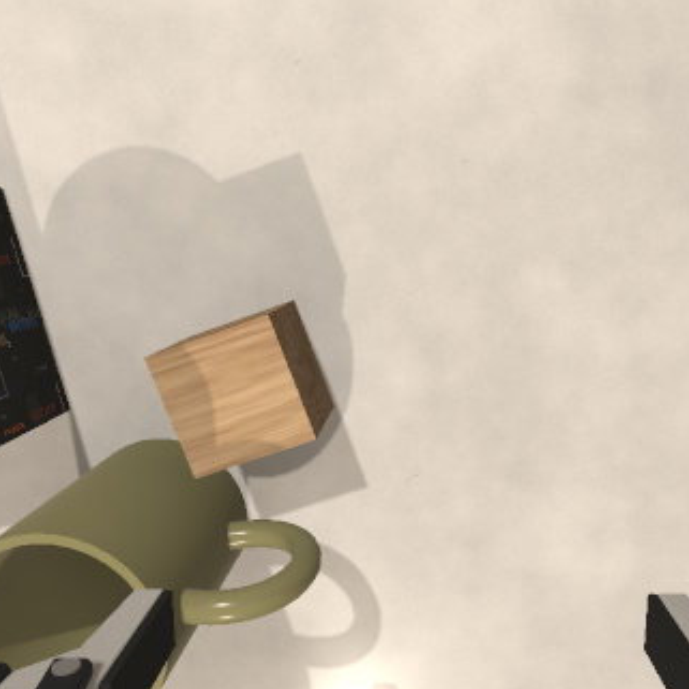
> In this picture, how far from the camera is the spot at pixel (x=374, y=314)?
271mm.
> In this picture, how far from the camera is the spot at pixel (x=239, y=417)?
239mm.
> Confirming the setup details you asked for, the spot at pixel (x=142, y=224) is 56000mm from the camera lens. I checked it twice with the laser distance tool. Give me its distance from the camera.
About 277mm, going by the photo. Is 56000mm a typo?
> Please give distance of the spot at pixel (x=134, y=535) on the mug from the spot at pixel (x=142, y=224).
117mm.
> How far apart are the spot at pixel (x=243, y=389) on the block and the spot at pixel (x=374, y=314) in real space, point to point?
61mm.
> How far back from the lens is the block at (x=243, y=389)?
237mm.
